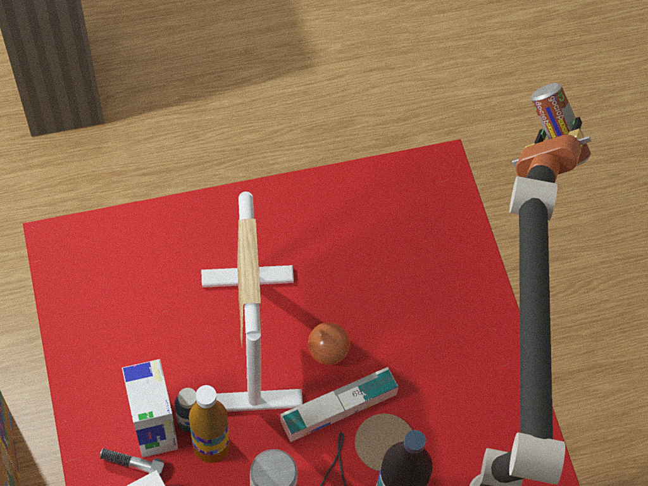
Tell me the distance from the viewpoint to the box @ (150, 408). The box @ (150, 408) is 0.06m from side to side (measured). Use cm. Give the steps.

Real size ≈ 6.0 cm (your figure)
Endpoints: (132, 412), (169, 404)
Size in pixels = √((169 − 132)² + (412 − 404)²) = 38 px
Focal length ≈ 1330 px
Distance from the camera = focal length × real size / size in pixels = 1330 × 6.0 / 38 = 210.0 cm
